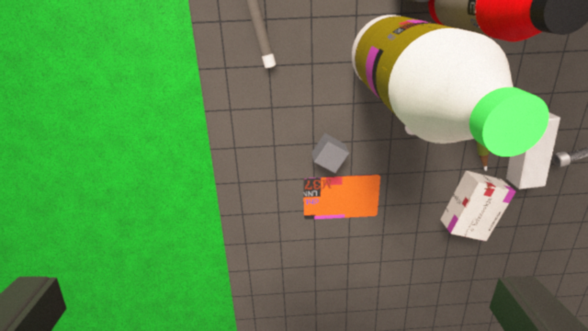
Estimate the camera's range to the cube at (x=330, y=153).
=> 0.37 m
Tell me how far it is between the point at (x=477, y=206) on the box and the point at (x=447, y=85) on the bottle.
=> 0.253 m
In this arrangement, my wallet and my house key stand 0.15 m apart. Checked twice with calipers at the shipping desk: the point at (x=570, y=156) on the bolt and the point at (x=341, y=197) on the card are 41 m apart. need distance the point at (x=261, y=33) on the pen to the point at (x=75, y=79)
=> 0.881 m
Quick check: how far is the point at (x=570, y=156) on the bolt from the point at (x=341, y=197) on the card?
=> I think there's been a mix-up: it looks like 0.252 m, not 41 m.
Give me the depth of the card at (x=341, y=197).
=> 0.422 m
